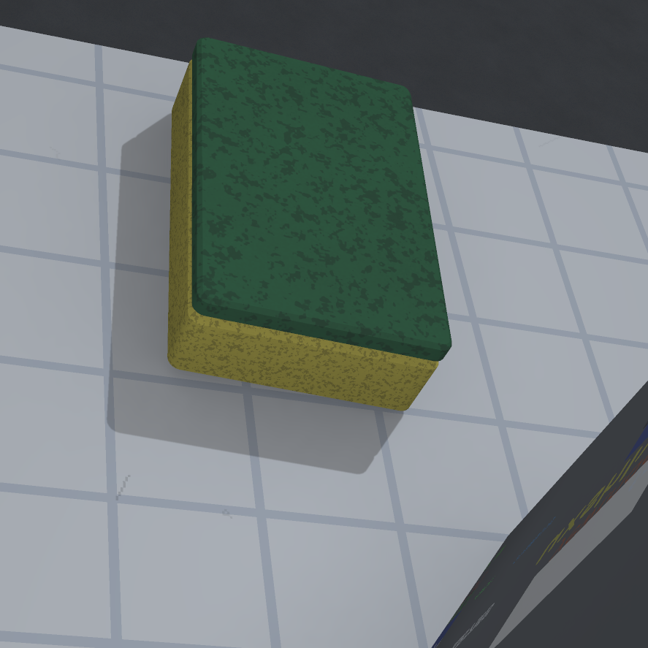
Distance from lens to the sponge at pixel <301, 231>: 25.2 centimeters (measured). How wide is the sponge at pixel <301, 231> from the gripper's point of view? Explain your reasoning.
Depth ≈ 25.2 cm (given)
Edges: (169, 221), (432, 226)
Size in pixels = √((432 − 169)² + (226 − 221)²) = 263 px
Focal length ≈ 1320 px
Physical size = depth × size in pixels / focal length = 25.2 × 263 / 1320 = 5.0 cm
